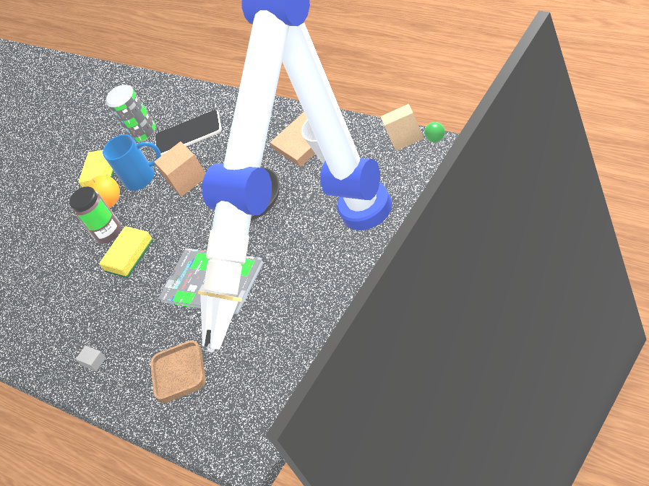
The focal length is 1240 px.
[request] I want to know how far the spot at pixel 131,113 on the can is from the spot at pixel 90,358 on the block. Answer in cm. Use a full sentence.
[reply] A string stretched from the spot at pixel 131,113 on the can to the spot at pixel 90,358 on the block would measure 60cm.
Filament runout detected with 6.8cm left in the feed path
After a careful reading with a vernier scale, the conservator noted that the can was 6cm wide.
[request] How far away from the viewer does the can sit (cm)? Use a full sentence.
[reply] The range from the camera to the can is 256cm.
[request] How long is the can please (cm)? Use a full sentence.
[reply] The span of the can along its longest direction is 13cm.
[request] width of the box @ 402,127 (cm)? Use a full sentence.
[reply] For the box @ 402,127, the width is 5cm.
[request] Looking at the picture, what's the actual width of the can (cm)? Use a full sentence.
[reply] For the can, the width is 6cm.
